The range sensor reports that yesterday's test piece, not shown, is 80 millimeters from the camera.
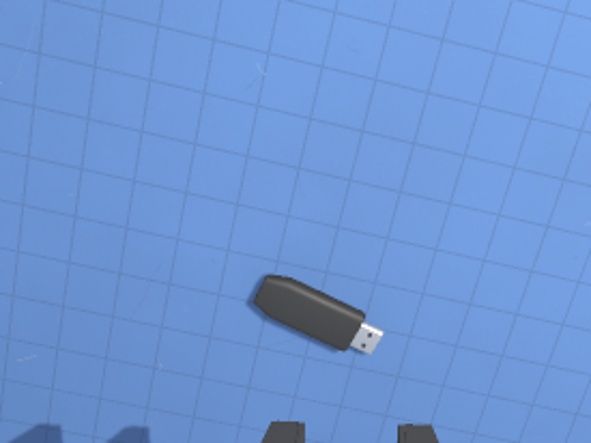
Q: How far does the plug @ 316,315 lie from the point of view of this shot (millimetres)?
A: 242 millimeters.
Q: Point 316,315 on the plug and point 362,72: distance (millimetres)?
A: 67 millimeters.
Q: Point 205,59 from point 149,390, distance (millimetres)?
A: 98 millimeters.
